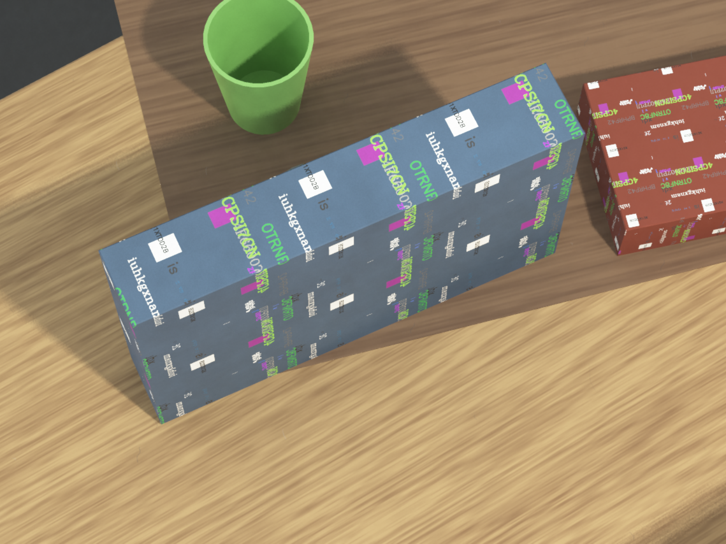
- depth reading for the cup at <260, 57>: 5 feet
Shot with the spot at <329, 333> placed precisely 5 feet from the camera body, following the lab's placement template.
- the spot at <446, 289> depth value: 5 feet
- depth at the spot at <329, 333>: 5 feet
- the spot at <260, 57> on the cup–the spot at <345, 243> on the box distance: 1 foot
